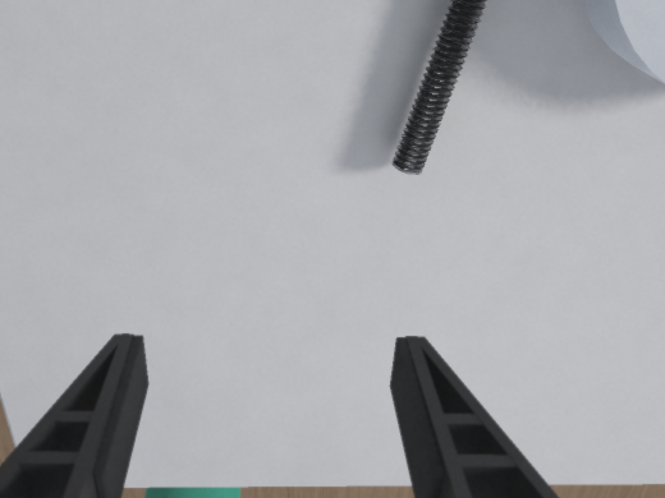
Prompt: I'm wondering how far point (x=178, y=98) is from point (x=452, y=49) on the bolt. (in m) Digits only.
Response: 0.08

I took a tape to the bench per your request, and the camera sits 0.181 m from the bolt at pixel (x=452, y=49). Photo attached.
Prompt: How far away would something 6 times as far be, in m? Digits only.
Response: 1.086

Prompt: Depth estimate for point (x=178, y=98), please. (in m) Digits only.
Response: 0.193

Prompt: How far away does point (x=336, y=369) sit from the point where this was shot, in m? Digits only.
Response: 0.253

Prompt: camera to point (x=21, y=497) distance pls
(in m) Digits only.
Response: 0.088

